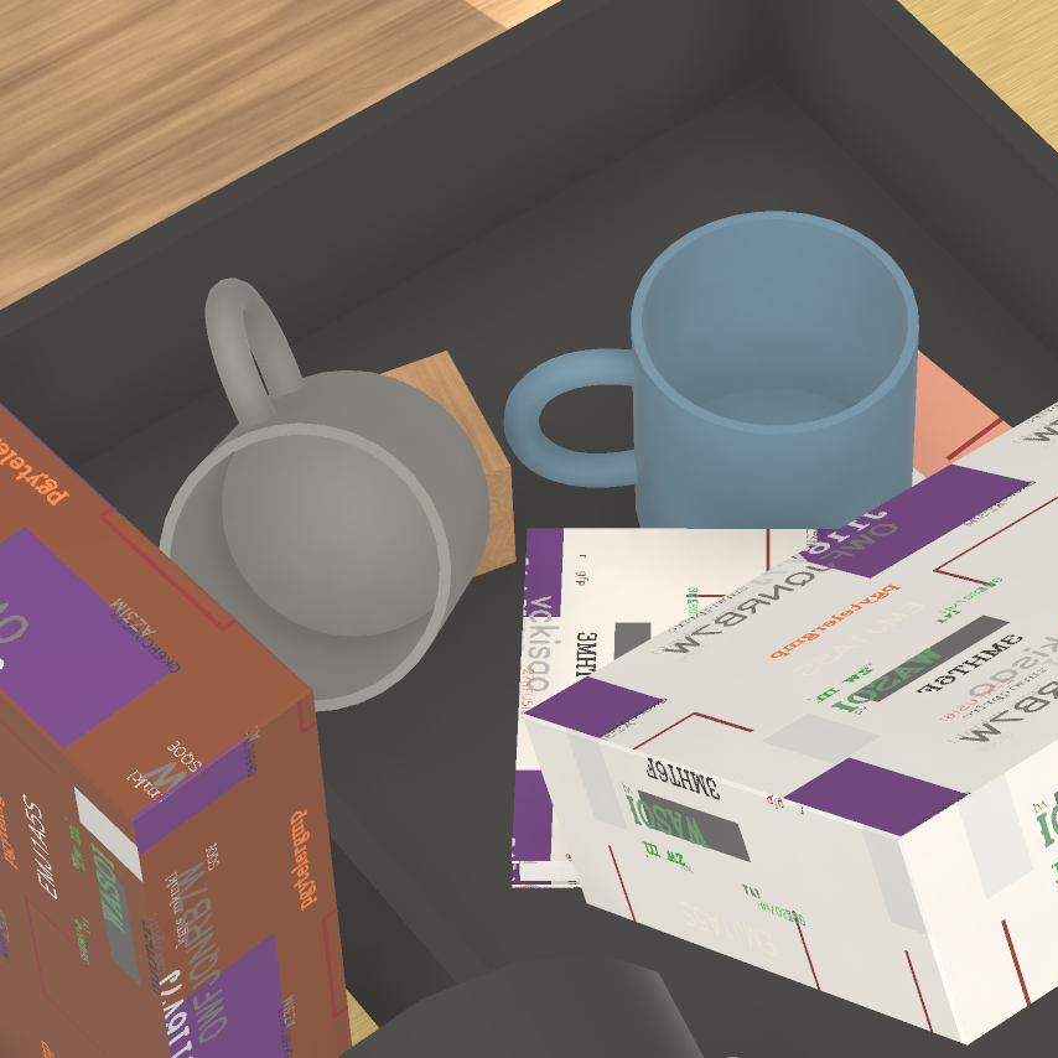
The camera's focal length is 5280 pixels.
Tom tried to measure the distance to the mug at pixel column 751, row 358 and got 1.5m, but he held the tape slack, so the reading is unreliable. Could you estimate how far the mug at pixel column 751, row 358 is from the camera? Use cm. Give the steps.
Physical size ≈ 10.7 cm
Opposite edges: (533, 370), (916, 370)
Size in pixels = 916 - 533 = 383 px
Distance from the camera = focal length * physical size / size in pixels = 5280 * 10.7 / 383 = 147.5 cm
